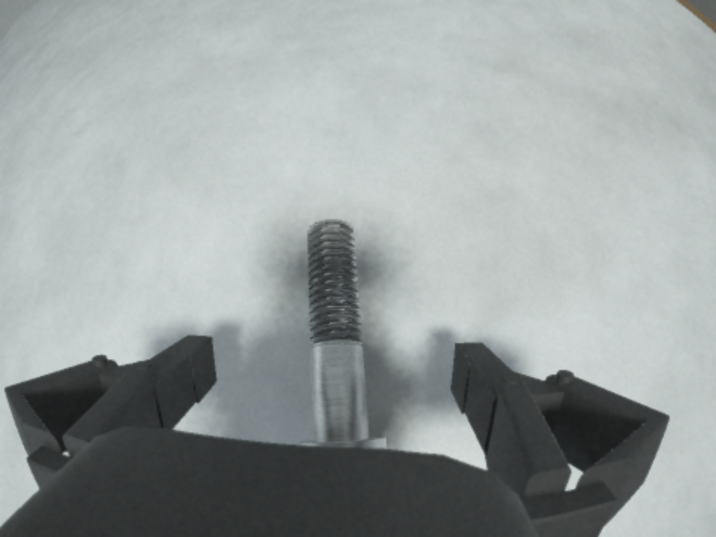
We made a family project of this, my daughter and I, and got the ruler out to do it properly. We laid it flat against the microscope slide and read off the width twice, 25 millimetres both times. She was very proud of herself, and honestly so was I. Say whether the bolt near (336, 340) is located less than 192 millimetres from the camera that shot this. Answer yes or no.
Yes

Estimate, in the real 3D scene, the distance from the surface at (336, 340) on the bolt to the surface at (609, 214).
152 millimetres

